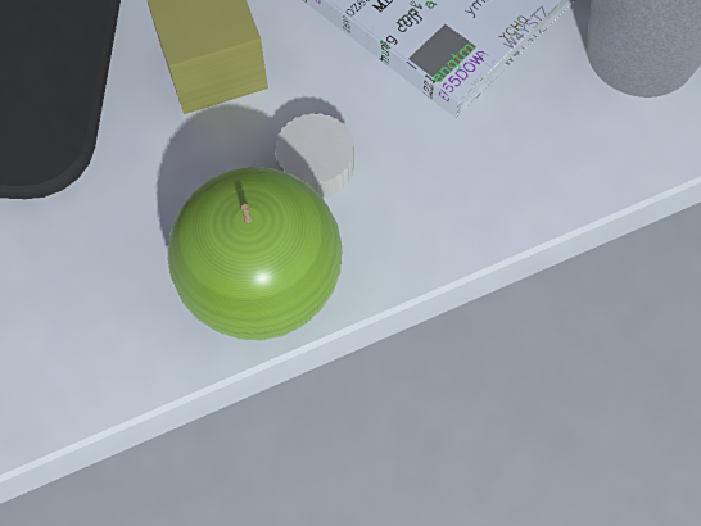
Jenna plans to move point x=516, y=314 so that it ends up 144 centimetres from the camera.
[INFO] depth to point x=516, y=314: 112 centimetres
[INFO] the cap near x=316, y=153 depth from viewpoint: 43 centimetres
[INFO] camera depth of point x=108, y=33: 46 centimetres
